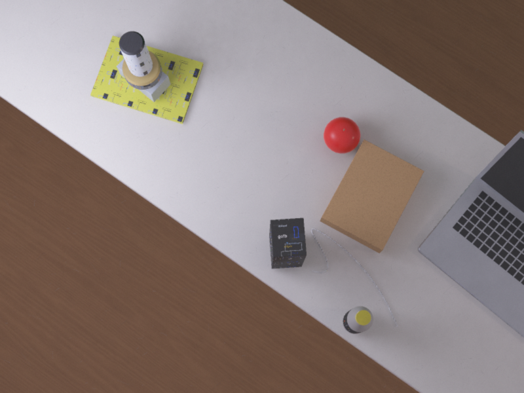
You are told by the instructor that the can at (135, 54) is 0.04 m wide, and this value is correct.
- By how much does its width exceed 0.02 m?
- 0.02 m
